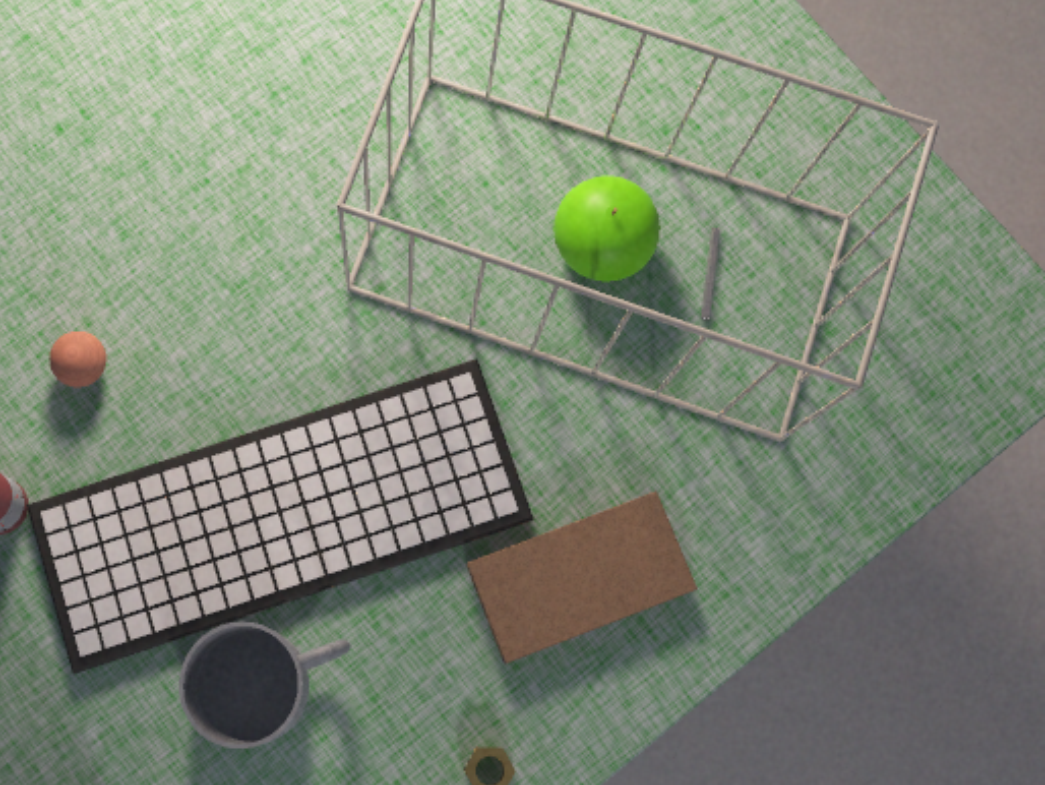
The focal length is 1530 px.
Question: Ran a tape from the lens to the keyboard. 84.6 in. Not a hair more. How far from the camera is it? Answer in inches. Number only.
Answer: 84.6

